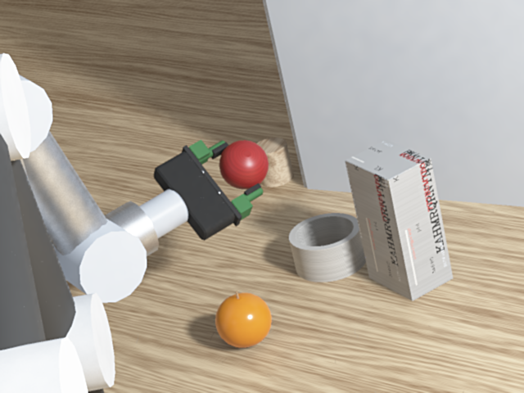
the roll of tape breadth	0.09 metres.
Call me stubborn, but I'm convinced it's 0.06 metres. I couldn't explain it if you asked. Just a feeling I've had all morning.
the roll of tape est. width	0.09 metres.
